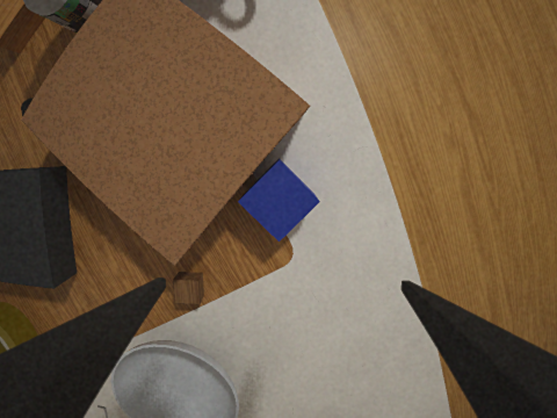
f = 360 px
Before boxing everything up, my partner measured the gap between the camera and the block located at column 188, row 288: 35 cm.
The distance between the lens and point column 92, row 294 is 38.2 cm.
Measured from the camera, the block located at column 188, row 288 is 35 cm away.
